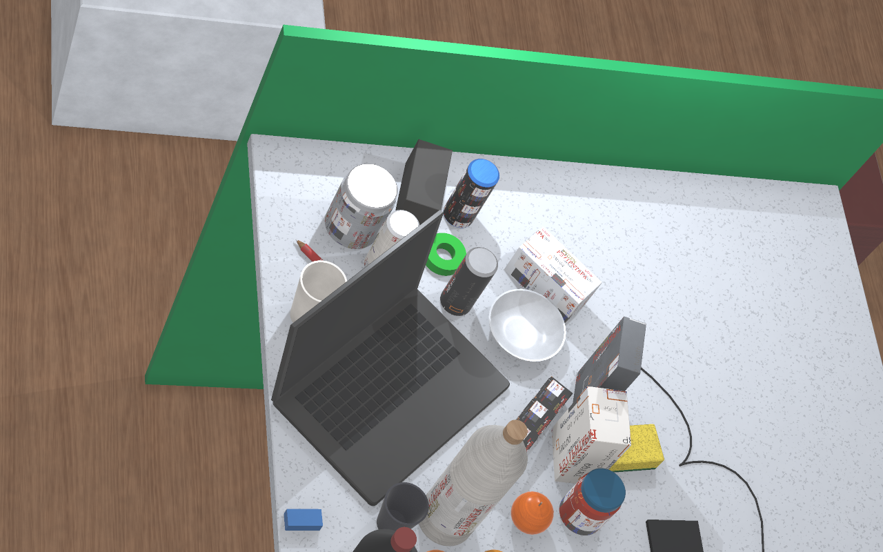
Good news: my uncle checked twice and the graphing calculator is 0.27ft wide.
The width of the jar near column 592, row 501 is 0.2ft.
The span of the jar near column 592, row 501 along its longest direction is 0.4ft.
